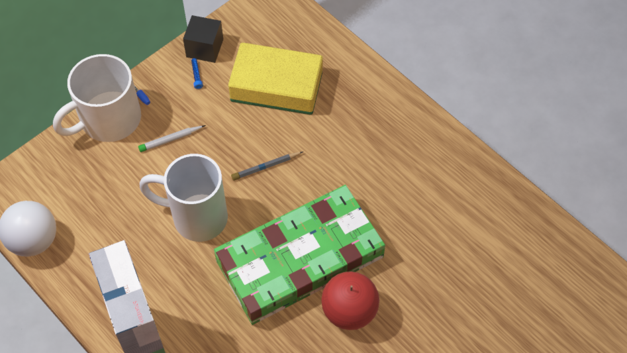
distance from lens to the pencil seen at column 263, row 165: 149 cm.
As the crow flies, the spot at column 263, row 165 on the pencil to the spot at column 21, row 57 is 65 cm.
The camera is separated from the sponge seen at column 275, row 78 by 153 cm.
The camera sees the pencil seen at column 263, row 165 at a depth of 149 cm.
